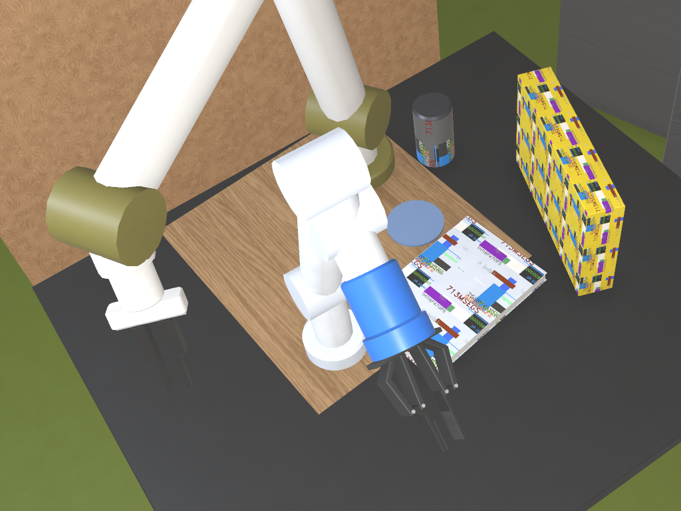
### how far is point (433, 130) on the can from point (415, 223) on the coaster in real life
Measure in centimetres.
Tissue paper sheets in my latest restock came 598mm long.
15.7

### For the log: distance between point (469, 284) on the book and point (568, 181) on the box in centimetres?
22.7

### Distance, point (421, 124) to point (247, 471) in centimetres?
62.8

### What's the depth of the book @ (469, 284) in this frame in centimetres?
147.6

